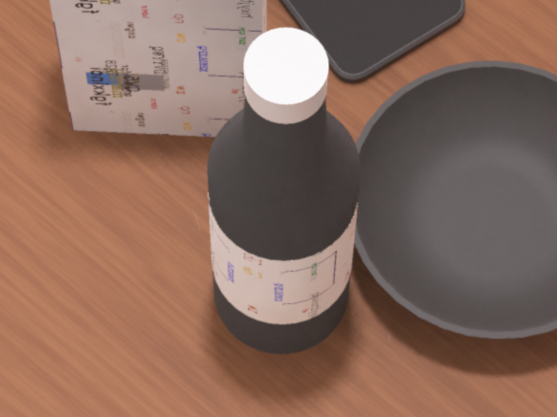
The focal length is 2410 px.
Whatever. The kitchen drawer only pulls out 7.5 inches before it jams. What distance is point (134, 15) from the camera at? approx. 38.9 inches
